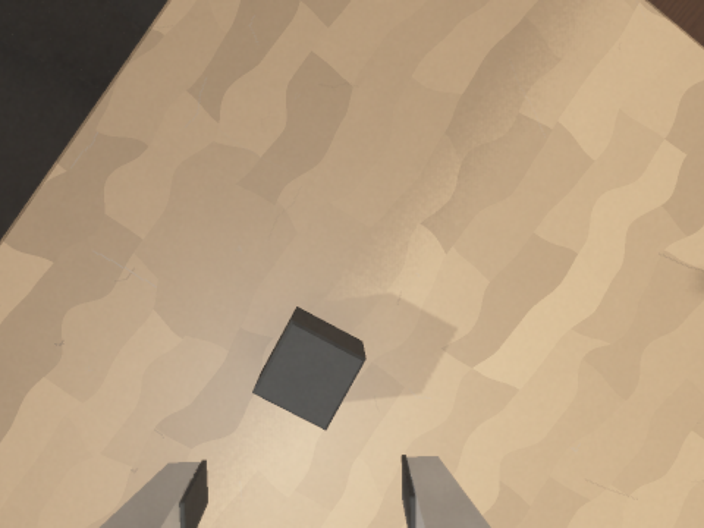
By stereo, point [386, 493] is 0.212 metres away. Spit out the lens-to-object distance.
You said it's 0.212 metres.
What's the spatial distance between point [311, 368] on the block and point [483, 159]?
I get 0.089 metres.
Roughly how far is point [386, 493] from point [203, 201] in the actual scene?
0.118 metres
